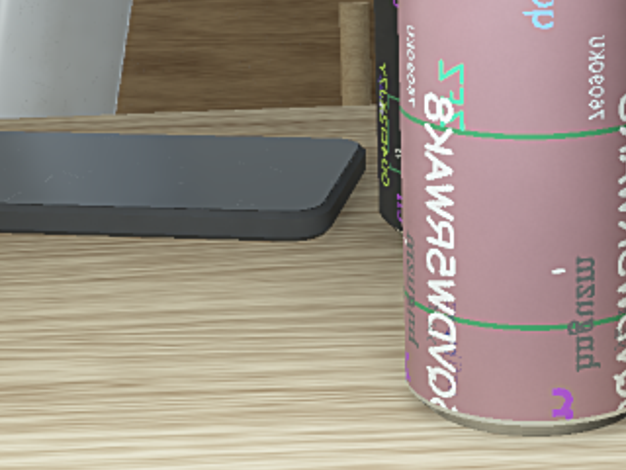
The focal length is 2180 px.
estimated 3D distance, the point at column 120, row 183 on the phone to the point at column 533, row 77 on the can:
202 millimetres
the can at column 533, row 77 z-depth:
410 millimetres
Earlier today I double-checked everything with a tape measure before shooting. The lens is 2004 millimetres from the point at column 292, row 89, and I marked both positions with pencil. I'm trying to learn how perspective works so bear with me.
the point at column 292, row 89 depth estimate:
2004 millimetres
